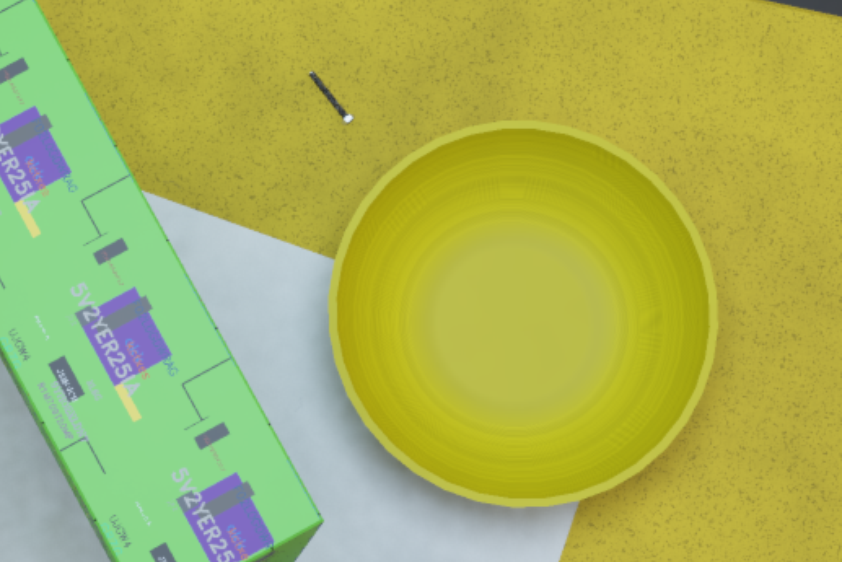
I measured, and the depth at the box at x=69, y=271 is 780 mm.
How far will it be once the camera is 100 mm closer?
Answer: 680 mm.
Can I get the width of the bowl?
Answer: About 129 mm.
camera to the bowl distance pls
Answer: About 1046 mm.
